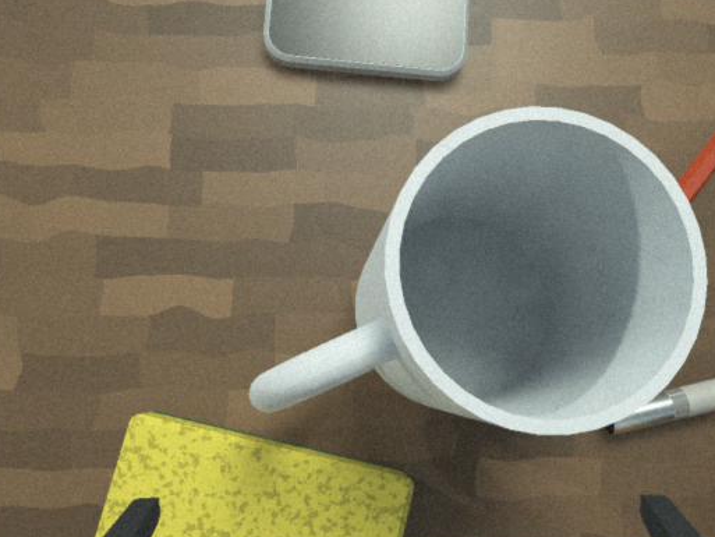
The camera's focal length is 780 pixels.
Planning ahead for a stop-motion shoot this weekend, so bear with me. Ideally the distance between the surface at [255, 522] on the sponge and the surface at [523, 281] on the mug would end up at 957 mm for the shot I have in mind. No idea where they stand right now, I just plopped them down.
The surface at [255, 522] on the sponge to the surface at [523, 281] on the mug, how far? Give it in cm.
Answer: Approx. 11.9 cm.
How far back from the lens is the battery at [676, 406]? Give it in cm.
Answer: Approx. 26.4 cm.
